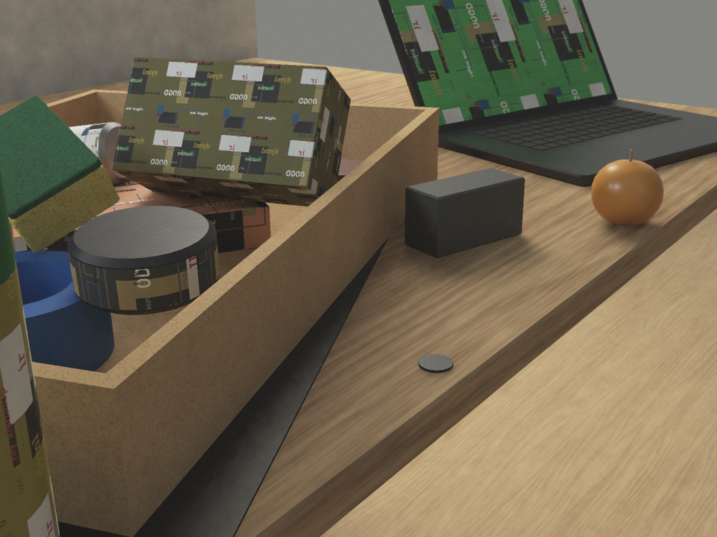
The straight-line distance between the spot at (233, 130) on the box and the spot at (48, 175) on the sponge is 15 cm.
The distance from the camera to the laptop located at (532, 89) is 118 cm.
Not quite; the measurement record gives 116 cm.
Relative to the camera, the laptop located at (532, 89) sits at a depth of 116 cm.
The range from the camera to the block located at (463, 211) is 71 cm.
